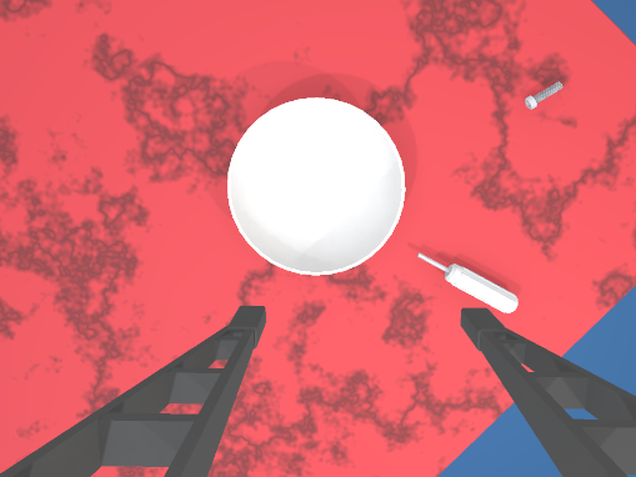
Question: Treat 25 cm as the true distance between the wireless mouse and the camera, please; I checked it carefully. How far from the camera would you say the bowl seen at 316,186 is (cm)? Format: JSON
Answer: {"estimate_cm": 48}

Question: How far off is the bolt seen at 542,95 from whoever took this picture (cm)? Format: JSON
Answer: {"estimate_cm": 45}

